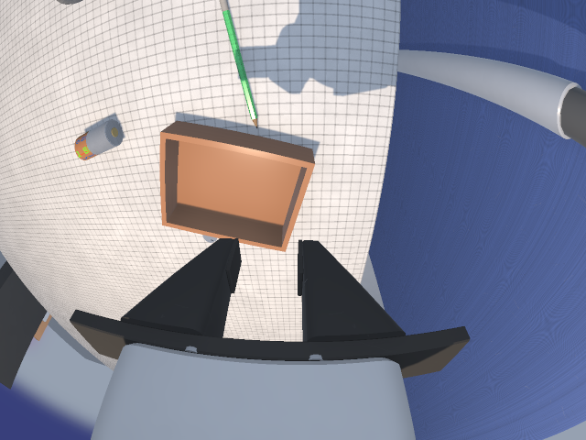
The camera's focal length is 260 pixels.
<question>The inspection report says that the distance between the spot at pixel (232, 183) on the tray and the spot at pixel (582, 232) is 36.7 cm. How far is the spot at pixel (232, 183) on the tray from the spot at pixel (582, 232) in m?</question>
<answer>0.367 meters</answer>
